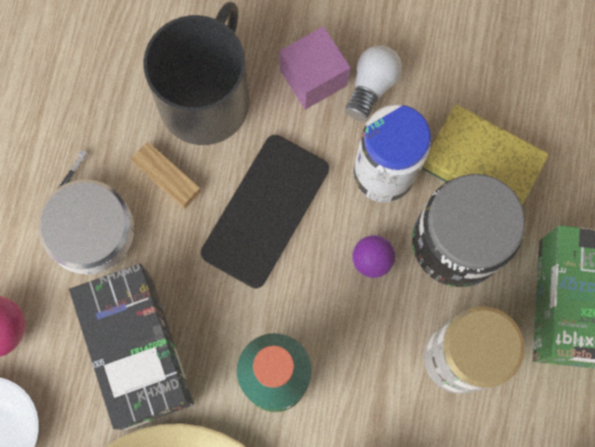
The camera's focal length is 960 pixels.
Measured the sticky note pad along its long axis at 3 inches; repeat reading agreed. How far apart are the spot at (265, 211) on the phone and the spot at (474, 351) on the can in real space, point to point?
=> Straight line: 9.9 inches.
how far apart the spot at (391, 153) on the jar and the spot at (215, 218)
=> Roughly 8 inches in a straight line.
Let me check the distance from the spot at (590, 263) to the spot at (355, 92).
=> roughly 10.6 inches
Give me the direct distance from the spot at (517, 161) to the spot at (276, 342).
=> 12.2 inches or so.
